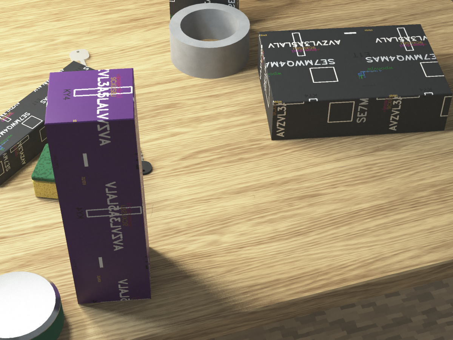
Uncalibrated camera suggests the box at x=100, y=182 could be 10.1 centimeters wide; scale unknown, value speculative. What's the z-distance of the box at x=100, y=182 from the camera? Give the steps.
Physical size ≈ 7.3 cm
Endpoints: (56, 189), (143, 181)
Size in the image = √((143 - 56)² + (189 - 181)²) = 87 px
Focal length ≈ 840 px
Depth = focal length × physical size / size in the image = 840 × 7.3 / 87 = 70.5 cm
